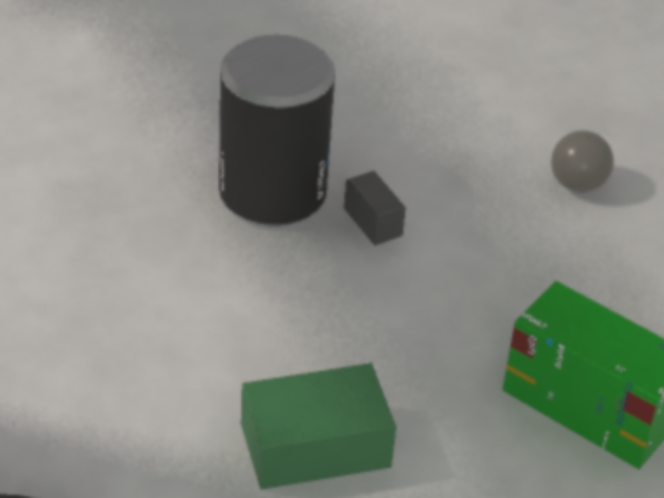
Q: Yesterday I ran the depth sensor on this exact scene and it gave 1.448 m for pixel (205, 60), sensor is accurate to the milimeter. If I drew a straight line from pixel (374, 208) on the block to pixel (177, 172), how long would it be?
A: 0.168 m.
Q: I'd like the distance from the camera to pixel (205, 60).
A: 1.448 m.
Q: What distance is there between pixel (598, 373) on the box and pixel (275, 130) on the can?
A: 0.291 m.
